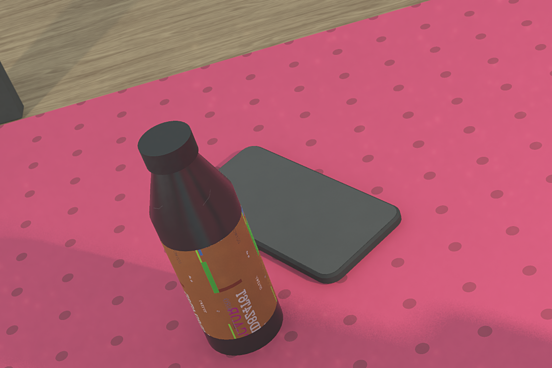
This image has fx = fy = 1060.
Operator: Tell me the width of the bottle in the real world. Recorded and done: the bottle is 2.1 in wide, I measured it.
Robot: 2.1 in
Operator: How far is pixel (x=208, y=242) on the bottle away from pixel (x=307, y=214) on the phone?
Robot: around 6.1 in
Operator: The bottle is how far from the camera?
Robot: around 25.5 in
